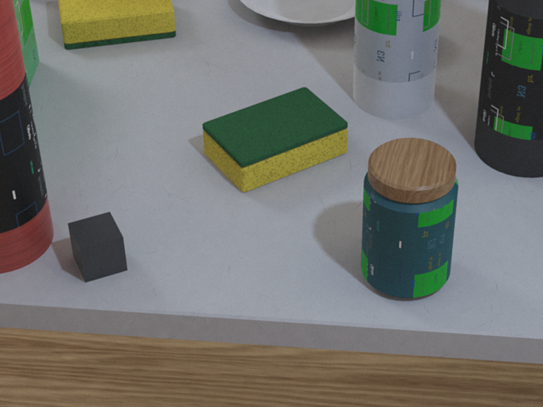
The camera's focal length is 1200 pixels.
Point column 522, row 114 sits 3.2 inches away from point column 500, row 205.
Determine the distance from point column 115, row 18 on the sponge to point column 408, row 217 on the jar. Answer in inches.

19.3 inches

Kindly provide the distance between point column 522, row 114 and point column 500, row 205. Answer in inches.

3.2 inches

